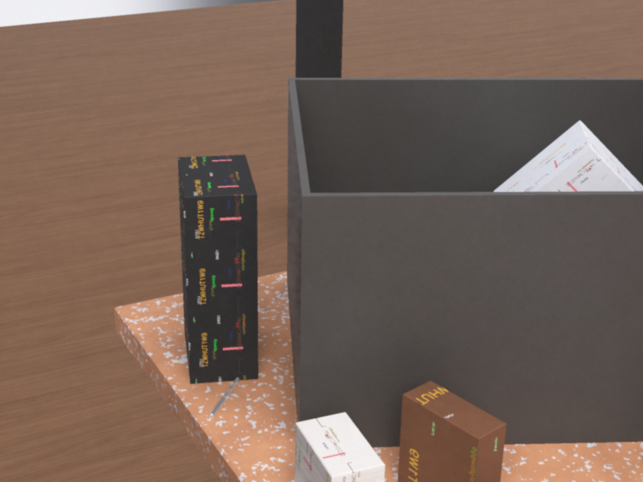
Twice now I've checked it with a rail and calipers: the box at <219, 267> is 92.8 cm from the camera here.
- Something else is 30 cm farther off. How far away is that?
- 122.8 cm
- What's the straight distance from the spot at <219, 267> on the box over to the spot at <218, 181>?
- 7.3 cm
